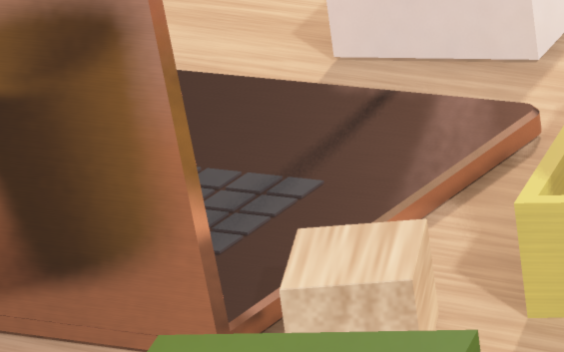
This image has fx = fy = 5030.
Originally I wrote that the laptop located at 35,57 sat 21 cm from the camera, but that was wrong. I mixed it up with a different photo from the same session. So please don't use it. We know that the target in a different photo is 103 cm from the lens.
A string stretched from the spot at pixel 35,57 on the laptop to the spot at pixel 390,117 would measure 24 cm.
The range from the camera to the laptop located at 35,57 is 178 cm.
